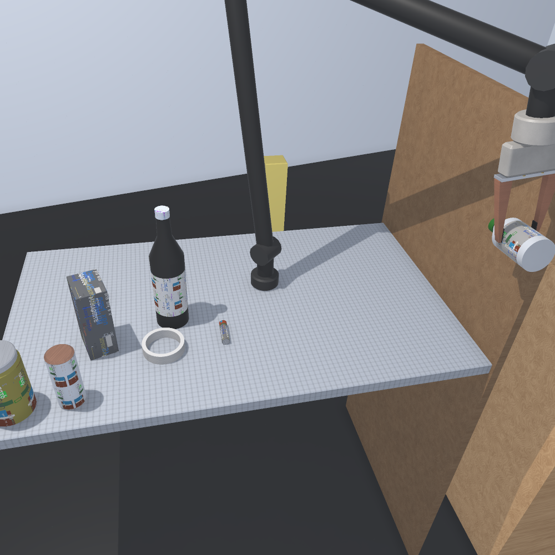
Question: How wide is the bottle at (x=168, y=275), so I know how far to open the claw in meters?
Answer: 0.074 m.

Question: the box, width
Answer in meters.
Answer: 0.066 m.

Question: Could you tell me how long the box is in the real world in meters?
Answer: 0.191 m.

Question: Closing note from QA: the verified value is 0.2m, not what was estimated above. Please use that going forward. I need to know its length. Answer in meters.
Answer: 0.2 m.

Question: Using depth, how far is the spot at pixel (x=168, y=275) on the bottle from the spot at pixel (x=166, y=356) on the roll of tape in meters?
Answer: 0.184 m.

